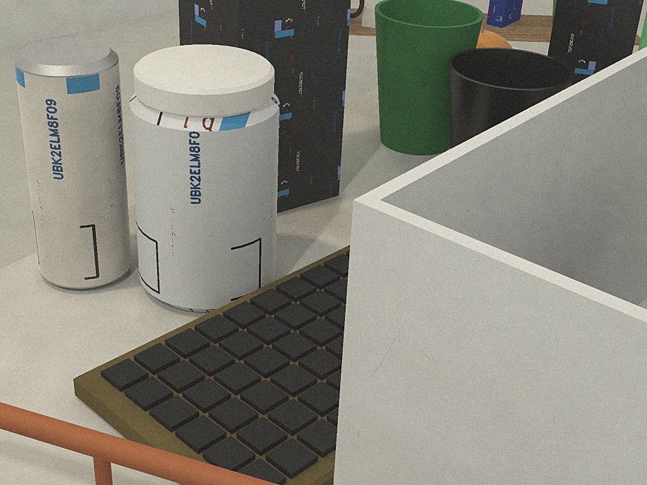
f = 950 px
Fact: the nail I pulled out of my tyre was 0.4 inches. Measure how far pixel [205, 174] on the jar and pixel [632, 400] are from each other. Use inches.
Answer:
11.2 inches.
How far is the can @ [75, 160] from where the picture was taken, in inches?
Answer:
19.6 inches.
